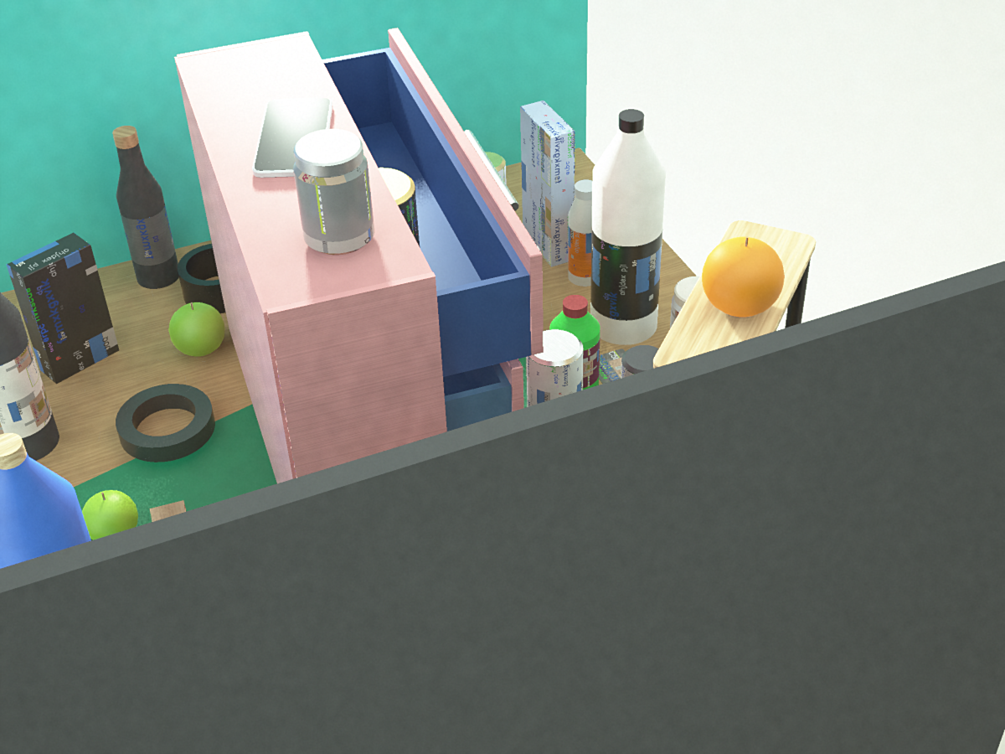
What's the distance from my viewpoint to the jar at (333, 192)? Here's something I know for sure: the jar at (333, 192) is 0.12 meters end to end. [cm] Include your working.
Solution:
Real size ≈ 12.0 cm (your figure)
Endpoints: (325, 130), (342, 254)
Apparent size = sqrt((342 - 325)^2 + (254 - 130)^2) = 125 px
Focal length ≈ 1370 px
Depth = focal length * real size / apparent size = 1370 * 12.0 / 125 = 131.5 cm
